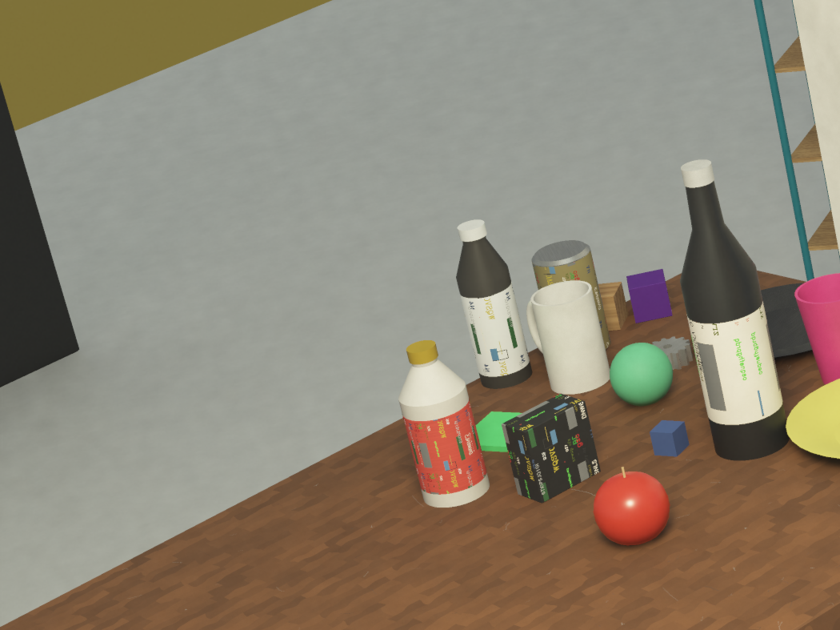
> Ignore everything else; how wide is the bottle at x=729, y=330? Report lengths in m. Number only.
0.07
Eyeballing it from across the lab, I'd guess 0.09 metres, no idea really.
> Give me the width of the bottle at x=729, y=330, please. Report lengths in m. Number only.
0.07
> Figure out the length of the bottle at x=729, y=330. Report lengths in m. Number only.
0.31
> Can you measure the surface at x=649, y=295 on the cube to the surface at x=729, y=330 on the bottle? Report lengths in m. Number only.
0.44
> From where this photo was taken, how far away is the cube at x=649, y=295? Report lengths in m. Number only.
3.18
